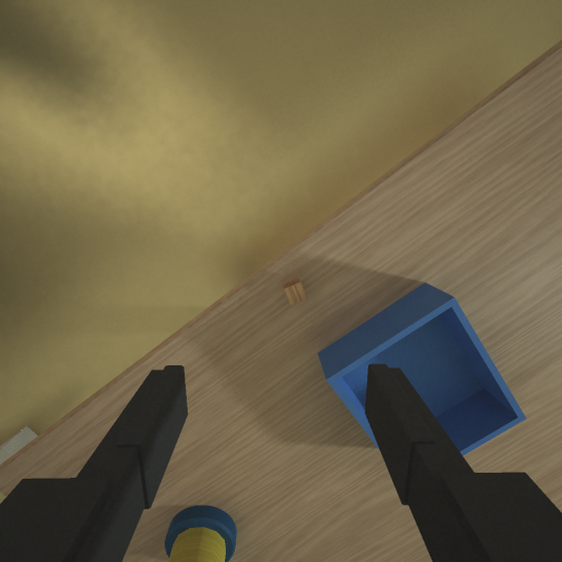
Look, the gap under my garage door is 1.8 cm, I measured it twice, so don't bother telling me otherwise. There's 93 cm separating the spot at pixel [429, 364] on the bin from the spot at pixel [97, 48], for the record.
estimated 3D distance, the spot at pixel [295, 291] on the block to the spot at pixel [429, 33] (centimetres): 84
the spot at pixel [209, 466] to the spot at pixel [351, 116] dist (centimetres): 79
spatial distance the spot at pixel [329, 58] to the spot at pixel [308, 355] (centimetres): 76
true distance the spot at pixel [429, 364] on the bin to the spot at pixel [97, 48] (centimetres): 93
